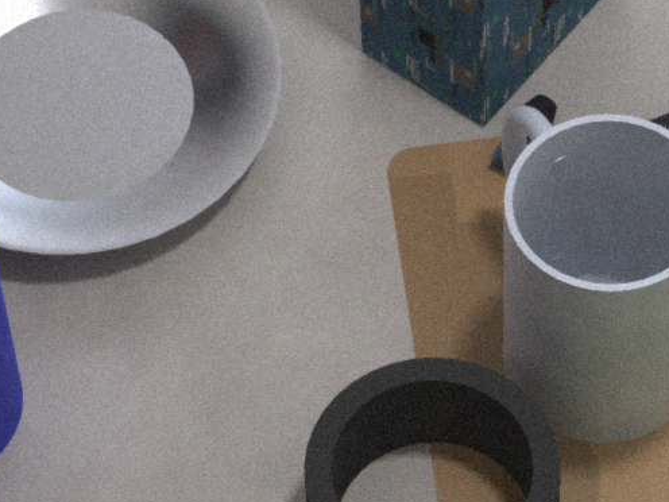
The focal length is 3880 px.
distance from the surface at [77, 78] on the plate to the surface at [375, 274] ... 0.5 feet
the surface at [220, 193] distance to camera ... 5.1 feet
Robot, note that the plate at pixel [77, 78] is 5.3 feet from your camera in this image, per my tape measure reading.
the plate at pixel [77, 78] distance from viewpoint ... 5.3 feet
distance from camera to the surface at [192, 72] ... 5.3 feet
